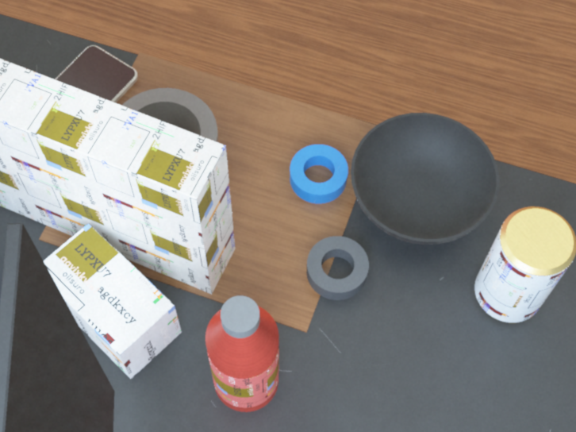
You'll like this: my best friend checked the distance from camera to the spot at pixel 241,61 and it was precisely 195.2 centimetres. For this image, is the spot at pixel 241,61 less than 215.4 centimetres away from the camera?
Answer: yes
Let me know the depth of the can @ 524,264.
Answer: 78 centimetres
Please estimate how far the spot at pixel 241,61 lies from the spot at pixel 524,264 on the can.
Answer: 126.5 centimetres
